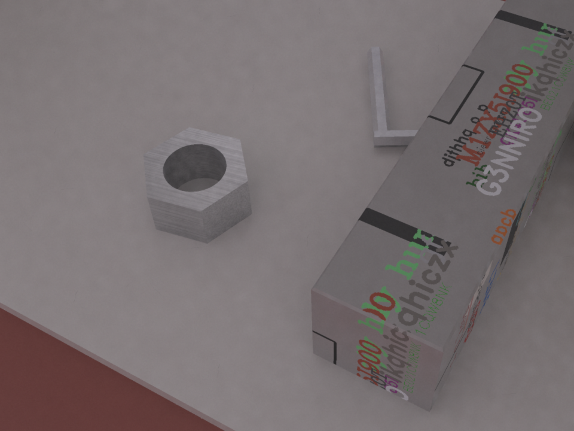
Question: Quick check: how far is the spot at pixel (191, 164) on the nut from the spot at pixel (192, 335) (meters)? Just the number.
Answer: 0.075

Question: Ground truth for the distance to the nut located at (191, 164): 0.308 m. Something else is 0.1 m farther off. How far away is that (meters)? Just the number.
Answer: 0.408

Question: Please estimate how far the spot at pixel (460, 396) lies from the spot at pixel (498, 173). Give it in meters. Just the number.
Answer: 0.073

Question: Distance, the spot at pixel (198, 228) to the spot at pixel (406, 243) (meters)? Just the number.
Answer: 0.083

